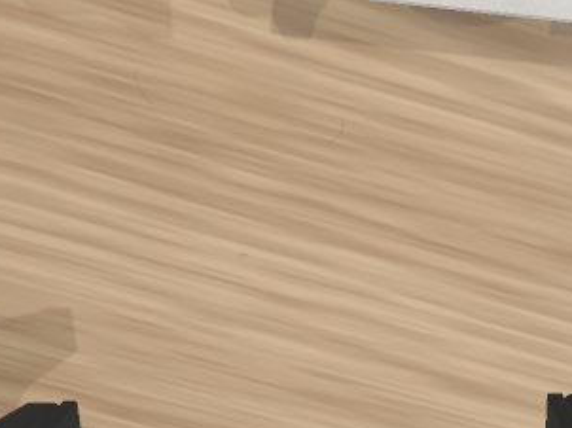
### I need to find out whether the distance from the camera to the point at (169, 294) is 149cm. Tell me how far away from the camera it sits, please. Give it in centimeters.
23

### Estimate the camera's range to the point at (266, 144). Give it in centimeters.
21

